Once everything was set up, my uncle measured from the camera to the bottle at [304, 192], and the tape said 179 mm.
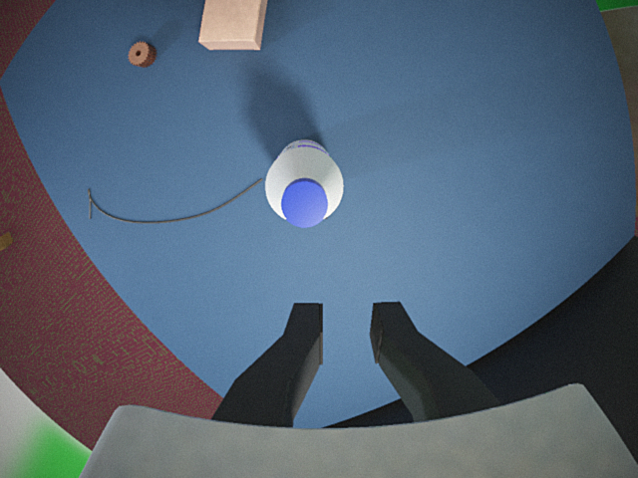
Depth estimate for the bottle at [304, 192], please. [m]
I'll go with the given 0.179 meters.
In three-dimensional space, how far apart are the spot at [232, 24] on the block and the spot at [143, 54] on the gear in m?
0.119 meters
